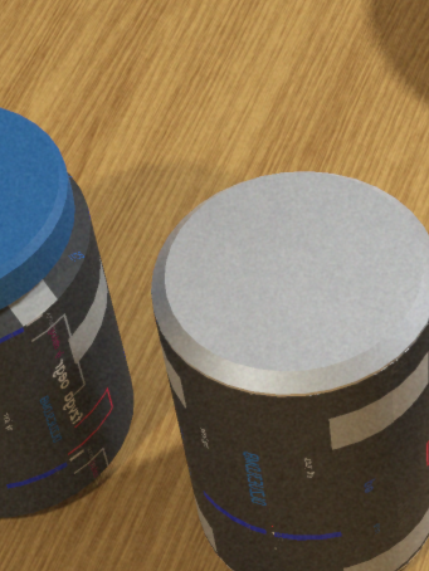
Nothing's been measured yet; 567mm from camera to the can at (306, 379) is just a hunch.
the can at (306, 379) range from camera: 412mm
